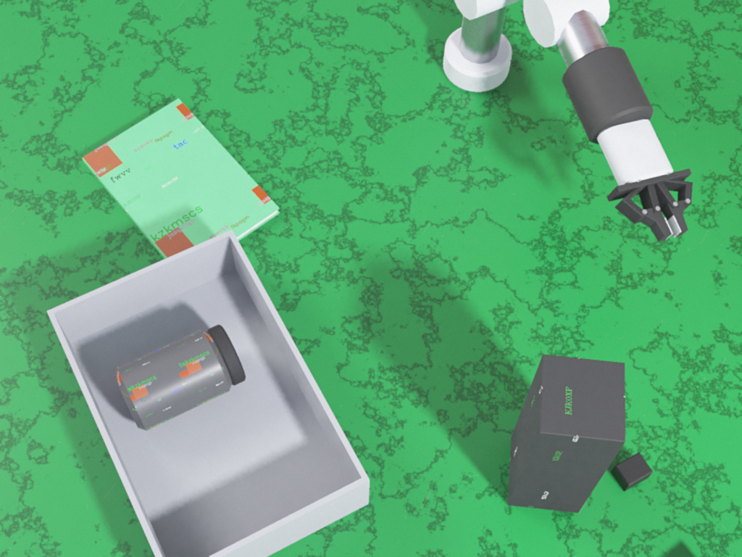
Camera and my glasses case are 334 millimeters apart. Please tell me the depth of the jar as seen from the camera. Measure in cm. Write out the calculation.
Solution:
Actual span ≈ 11.5 cm
Endpoints: (125, 402), (236, 351)
Span in pixels = √((236 − 125)² + (402 − 351)²) = 122 px
Focal length ≈ 1090 px
Distance = focal length × actual span ÷ span in pixels = 1090 × 11.5 ÷ 122 = 102.7 cm
